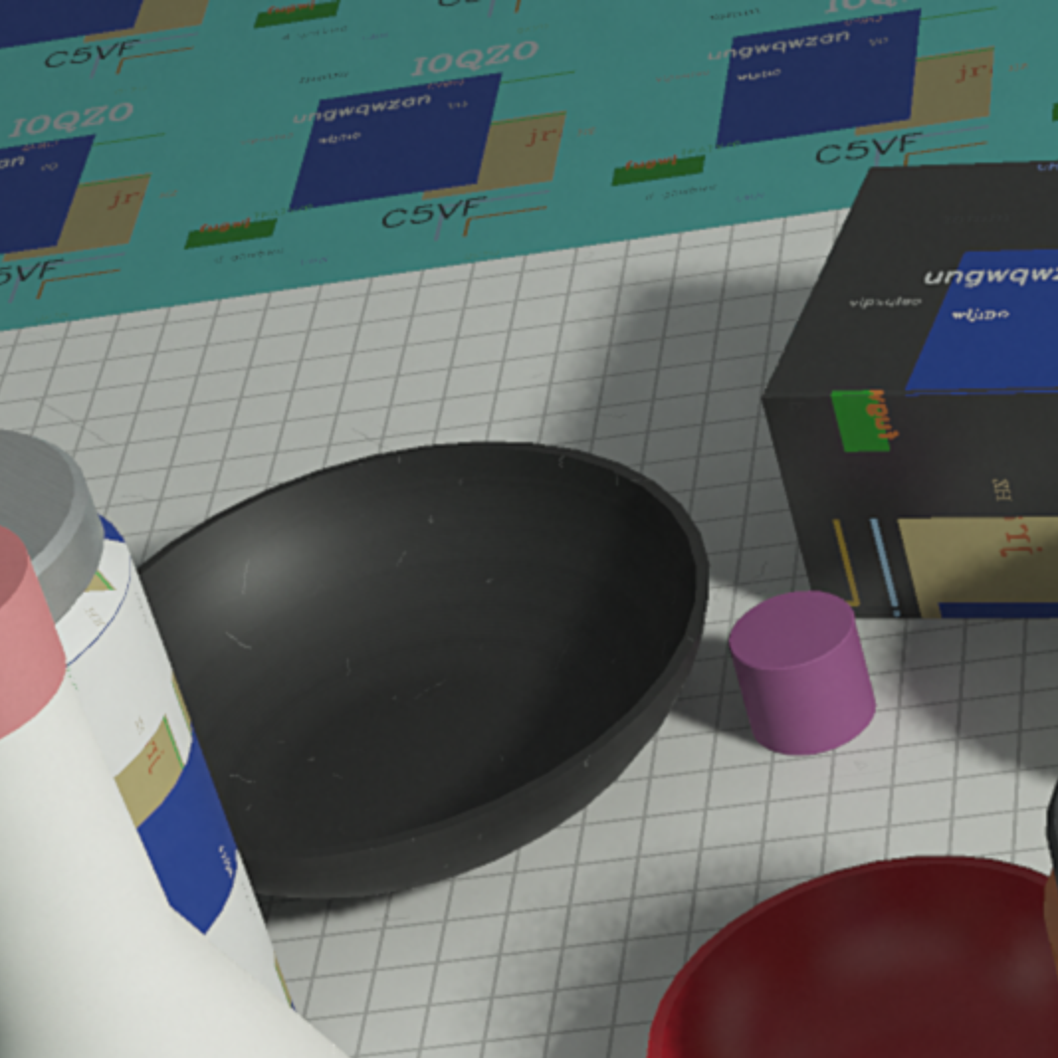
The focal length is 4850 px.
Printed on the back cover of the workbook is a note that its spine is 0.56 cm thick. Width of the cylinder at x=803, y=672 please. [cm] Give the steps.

Distance from the camera ≈ 106.2 cm
Endpoints: (741, 688), (864, 658)
Size in pixels = sqrt((864 - 741)^2 + (688 - 658)^2) = 127 px
Actual size = distance from the camera * size in pixels / focal length = 106.2 * 127 / 4850 = 2.8 cm
